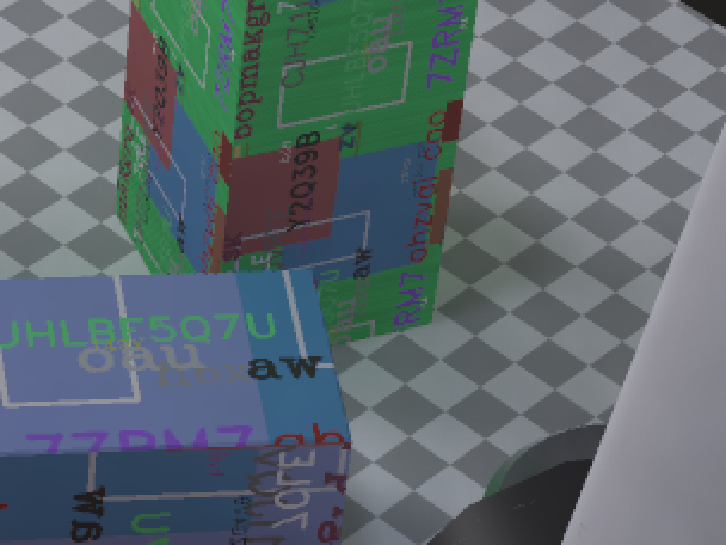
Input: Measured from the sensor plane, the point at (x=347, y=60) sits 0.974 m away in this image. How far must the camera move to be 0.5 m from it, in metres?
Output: 0.474 m.
